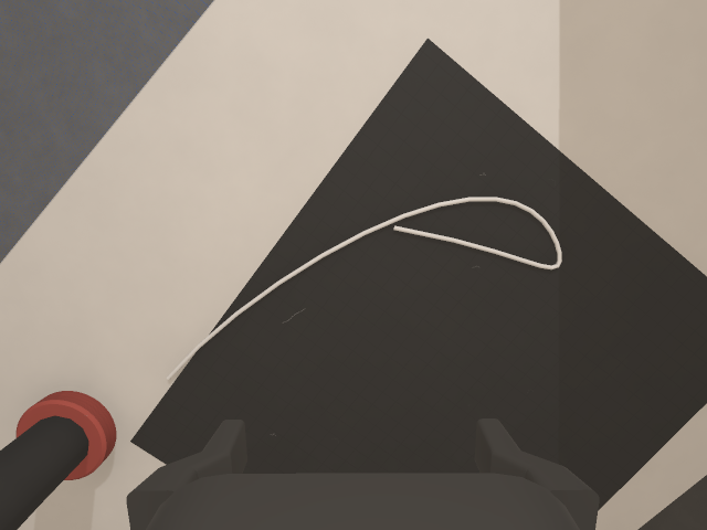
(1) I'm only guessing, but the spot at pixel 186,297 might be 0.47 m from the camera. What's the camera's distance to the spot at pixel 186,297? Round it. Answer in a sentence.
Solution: The camera sees the spot at pixel 186,297 at a depth of 0.41 m.
